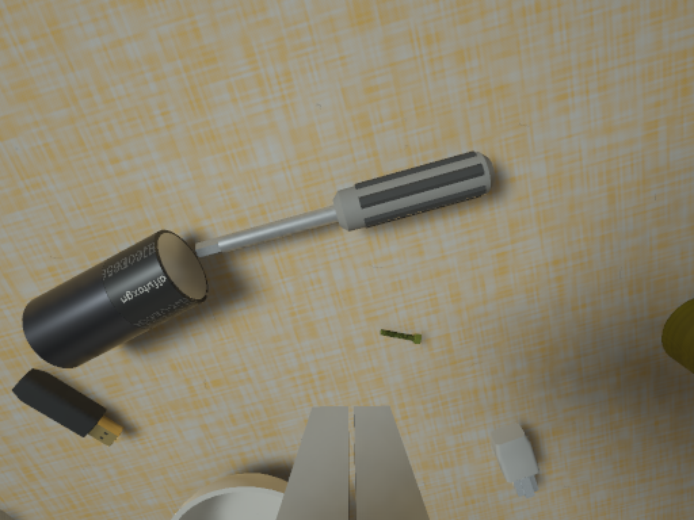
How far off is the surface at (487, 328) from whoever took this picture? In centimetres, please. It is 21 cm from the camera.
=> 21
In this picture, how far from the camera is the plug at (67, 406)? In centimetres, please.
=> 19.8
